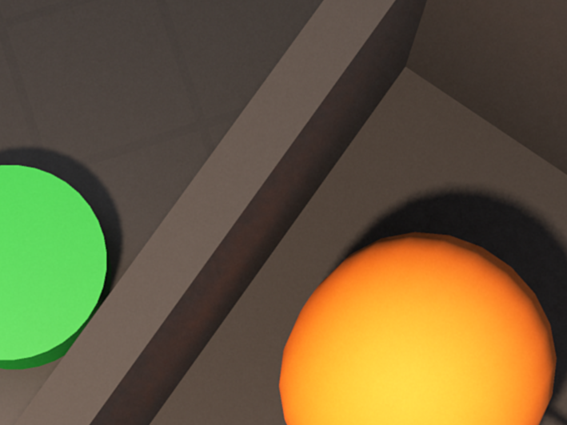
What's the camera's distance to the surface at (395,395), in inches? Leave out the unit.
17.5
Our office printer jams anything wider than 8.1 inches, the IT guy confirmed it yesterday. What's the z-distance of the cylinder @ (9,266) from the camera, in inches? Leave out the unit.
19.7
